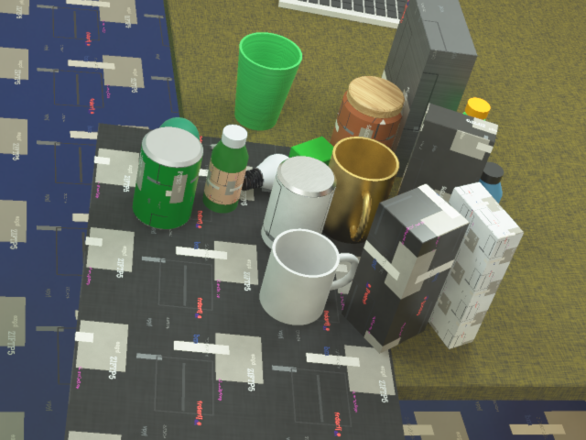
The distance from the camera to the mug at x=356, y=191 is 1.41 meters.
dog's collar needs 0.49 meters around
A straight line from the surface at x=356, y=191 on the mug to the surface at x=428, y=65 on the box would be 0.2 meters long.
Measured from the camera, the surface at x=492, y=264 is 1.27 meters away.
